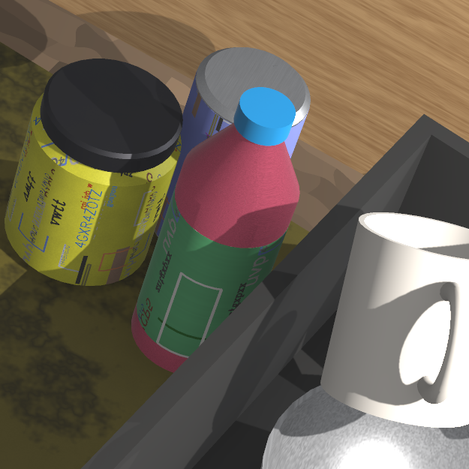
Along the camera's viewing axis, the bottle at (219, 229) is 1.3 m out.
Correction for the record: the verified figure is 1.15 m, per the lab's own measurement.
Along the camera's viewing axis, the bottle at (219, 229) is 1.15 m out.
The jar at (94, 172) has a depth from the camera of 1.18 m.
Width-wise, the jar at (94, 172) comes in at 0.07 m.
